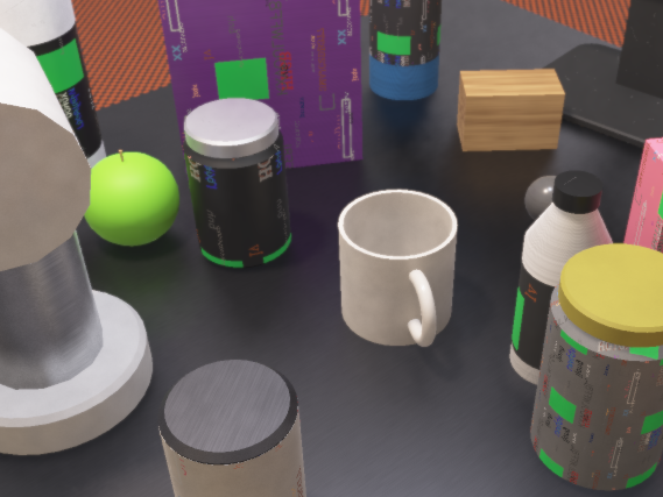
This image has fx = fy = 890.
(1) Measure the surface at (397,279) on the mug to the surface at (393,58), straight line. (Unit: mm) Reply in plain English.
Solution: Straight line: 384mm.
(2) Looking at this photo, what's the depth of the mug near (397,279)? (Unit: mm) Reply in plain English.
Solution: The camera is 624mm from the mug near (397,279).
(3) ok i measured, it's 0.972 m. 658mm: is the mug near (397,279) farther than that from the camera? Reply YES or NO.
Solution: YES
